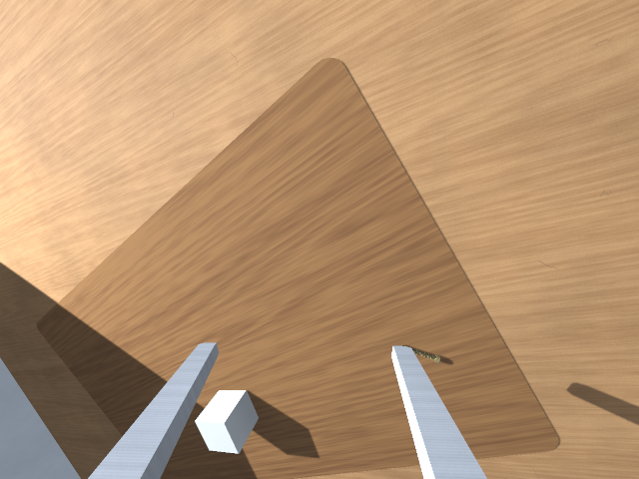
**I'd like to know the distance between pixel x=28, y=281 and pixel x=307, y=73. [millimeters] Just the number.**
383

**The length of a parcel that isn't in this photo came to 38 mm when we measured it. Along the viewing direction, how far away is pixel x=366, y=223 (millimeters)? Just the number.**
155

